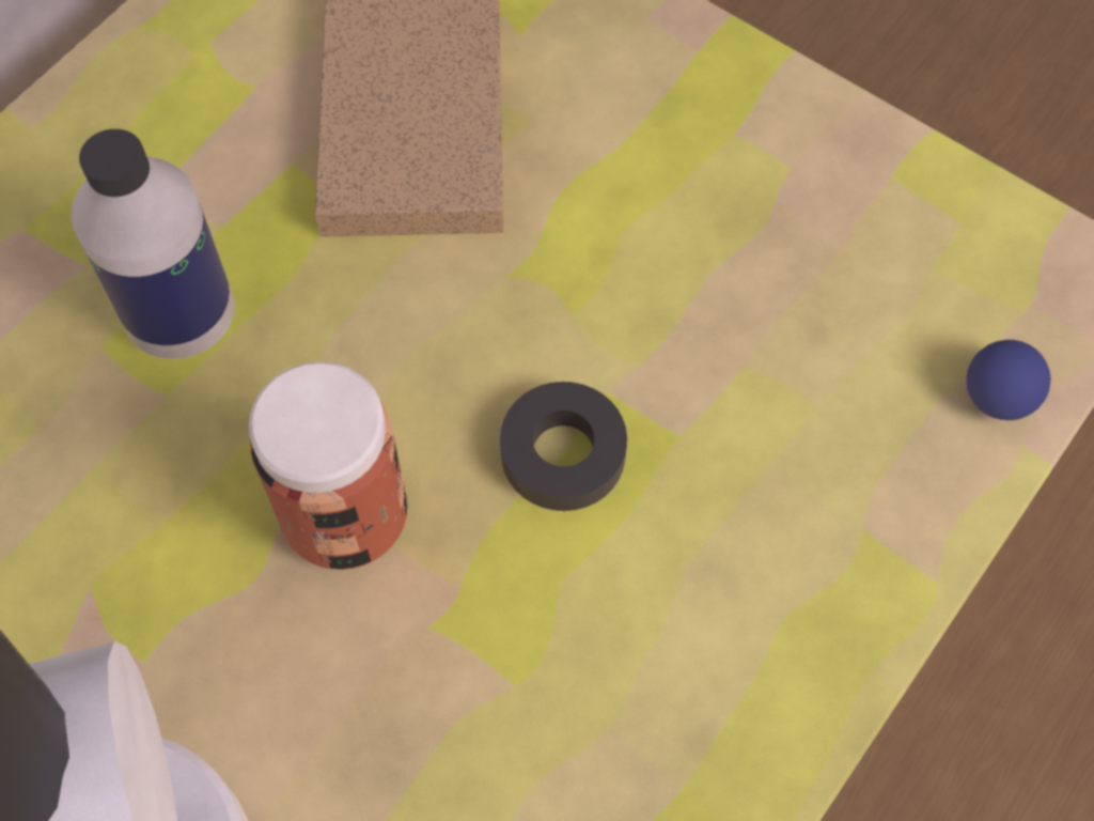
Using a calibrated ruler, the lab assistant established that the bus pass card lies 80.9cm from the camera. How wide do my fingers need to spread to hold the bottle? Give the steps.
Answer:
Depth ≈ 74.4 cm
Edge pixels: (94, 269), (203, 215)
Span in pixels = sqrt((203 - 94)^2 + (269 - 215)^2) = 122 px
Focal length ≈ 1500 px
Real span = depth * span in pixels / focal length = 74.4 * 122 / 1500 = 6.1 cm
